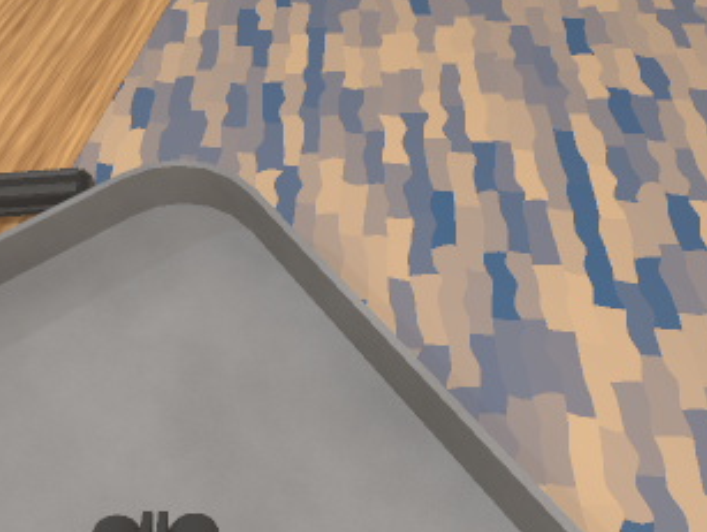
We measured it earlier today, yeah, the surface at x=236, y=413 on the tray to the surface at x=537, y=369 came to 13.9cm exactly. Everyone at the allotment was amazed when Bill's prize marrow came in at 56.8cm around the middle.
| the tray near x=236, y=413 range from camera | 30.1cm |
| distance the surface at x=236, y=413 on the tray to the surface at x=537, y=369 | 13.9cm |
